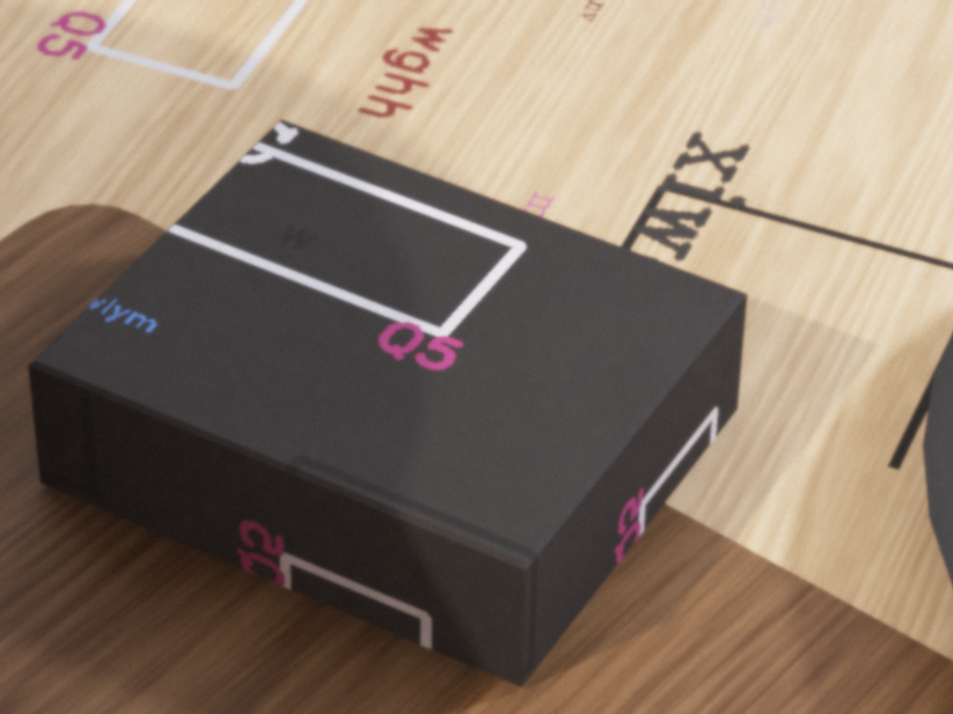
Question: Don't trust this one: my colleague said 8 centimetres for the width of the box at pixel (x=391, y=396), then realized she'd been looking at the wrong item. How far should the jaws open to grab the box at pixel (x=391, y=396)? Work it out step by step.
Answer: Depth ≈ 54.9 cm
Edges: (122, 273), (664, 503)
Apparent size = √((664 - 122)² + (503 - 273)²) = 589 px
Focal length ≈ 3450 px
Physical size = depth · apparent size / focal length = 54.9 · 589 / 3450 = 9.4 cm
